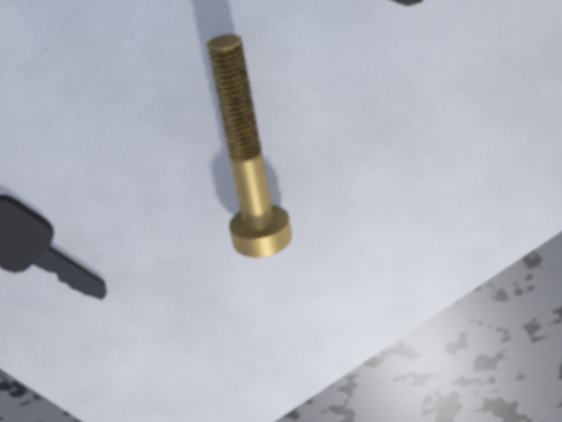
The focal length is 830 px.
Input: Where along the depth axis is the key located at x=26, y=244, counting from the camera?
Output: 266 millimeters
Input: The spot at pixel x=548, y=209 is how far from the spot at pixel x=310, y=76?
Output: 92 millimeters
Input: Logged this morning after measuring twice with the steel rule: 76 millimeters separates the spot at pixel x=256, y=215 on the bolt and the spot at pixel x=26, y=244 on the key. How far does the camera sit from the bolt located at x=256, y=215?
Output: 252 millimeters
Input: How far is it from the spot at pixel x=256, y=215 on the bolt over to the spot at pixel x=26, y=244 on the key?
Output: 76 millimeters
